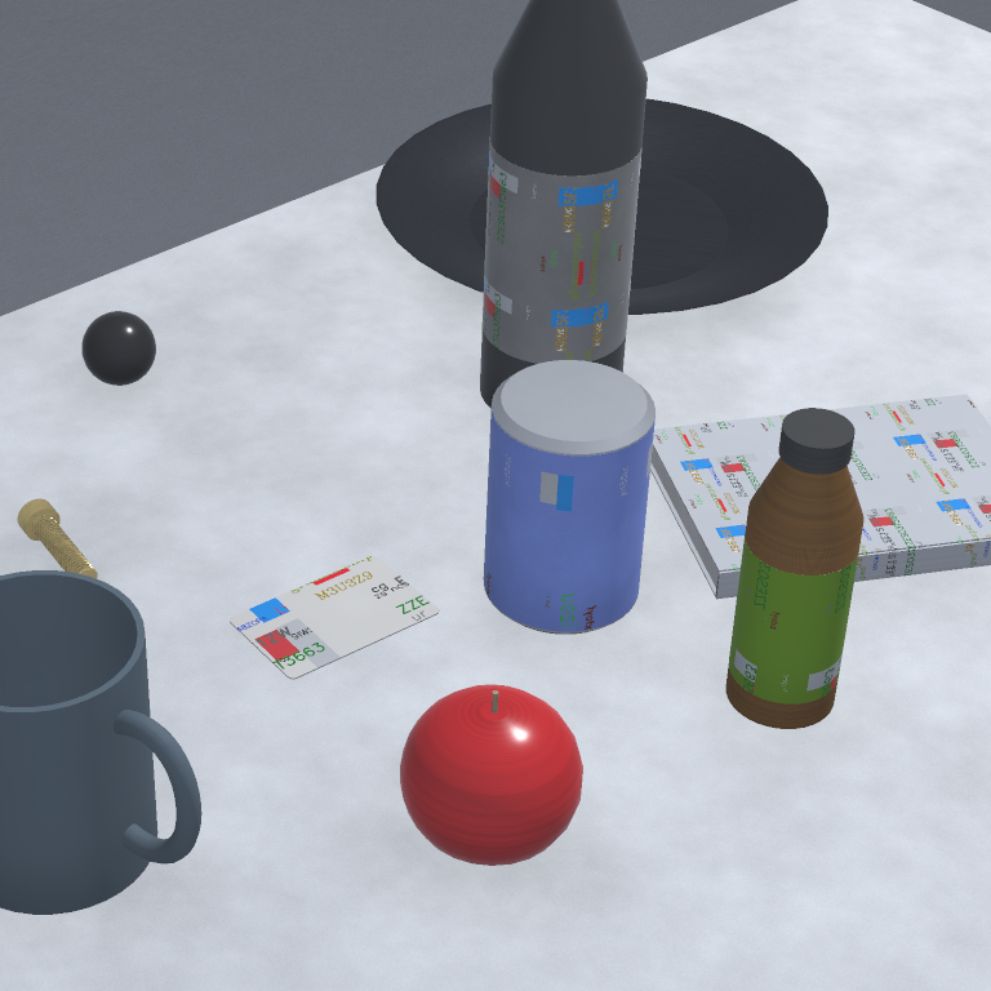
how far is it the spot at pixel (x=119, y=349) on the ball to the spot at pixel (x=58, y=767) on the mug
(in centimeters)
38 centimetres.
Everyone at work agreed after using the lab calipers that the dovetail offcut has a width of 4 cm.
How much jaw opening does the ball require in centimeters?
3.9 centimetres.
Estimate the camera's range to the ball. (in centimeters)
124.6 centimetres.
